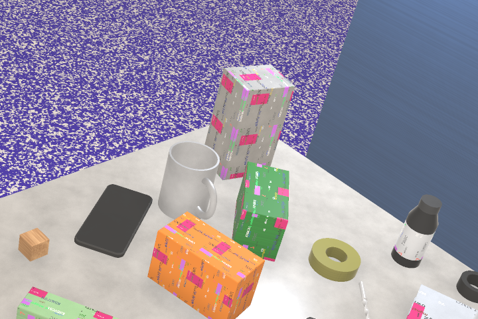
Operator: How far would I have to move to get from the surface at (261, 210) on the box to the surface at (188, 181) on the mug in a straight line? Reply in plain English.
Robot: Somewhere around 11 cm.
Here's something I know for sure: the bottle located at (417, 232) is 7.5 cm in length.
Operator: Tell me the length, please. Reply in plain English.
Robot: 7.5 cm, as you mentioned.
